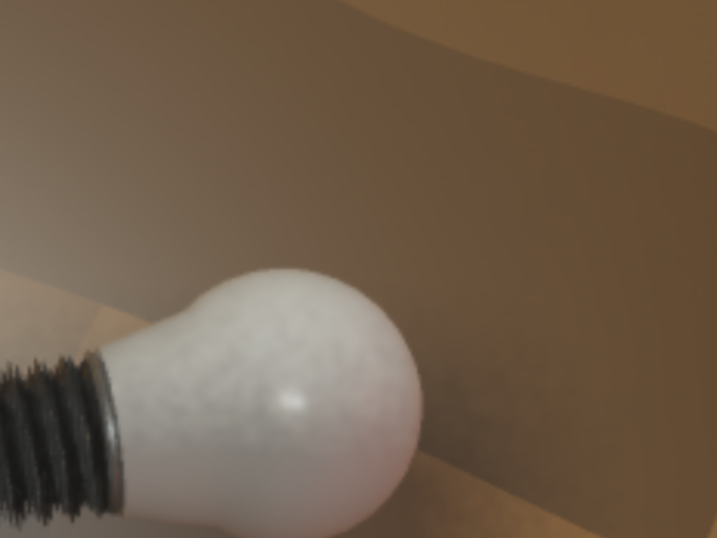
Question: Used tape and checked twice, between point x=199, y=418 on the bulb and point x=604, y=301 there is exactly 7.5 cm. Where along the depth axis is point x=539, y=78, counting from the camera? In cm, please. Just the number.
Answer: 25.2

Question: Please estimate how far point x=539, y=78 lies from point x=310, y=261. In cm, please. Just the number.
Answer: 4.5

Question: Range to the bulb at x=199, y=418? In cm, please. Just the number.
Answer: 20

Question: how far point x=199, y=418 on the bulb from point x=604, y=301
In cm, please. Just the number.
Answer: 7.5

